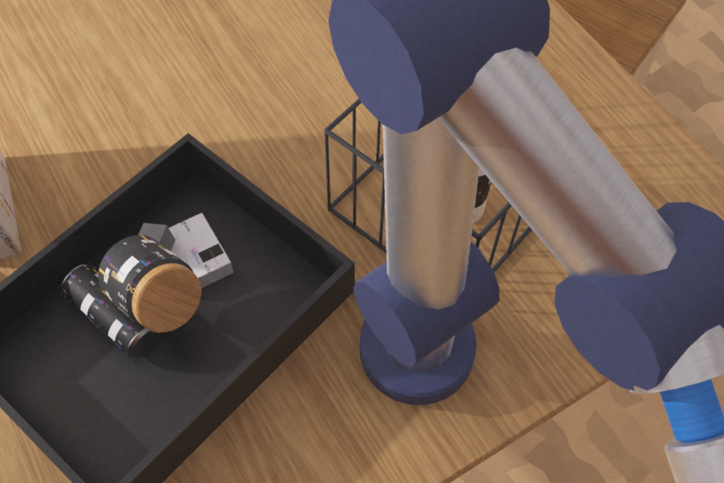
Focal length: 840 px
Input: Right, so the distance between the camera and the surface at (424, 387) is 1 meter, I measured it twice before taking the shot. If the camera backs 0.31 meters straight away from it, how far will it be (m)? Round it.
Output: That comes to 1.31 meters.
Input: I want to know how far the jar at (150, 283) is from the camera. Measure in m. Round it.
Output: It's 0.93 meters away.
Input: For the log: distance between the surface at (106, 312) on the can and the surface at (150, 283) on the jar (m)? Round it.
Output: It comes to 0.12 meters.
